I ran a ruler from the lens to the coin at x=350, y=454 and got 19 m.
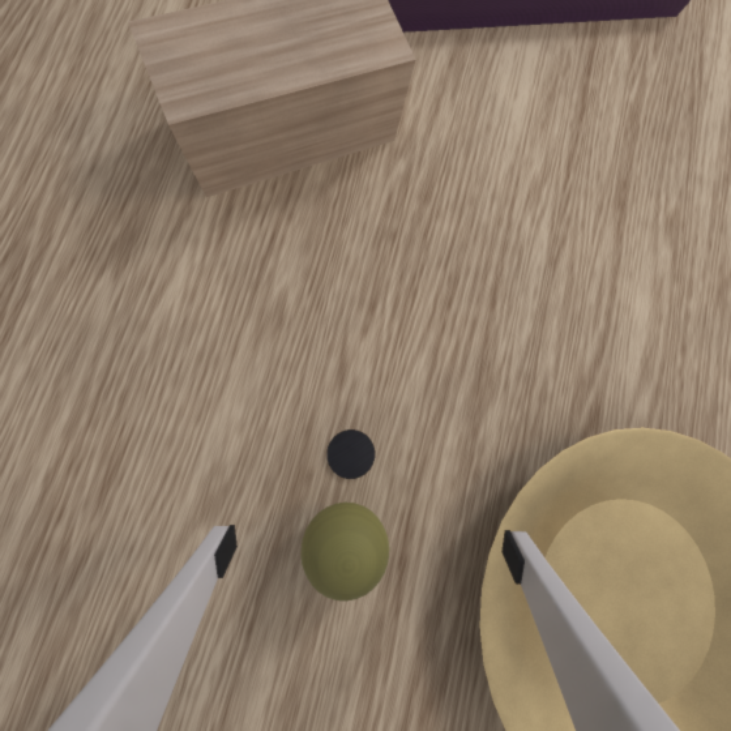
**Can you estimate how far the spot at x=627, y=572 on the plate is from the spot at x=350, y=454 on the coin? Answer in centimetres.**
16.1 centimeters

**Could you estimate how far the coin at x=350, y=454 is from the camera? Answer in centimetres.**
It looks closer to 19 centimeters, so I'd double-check that 19 m.

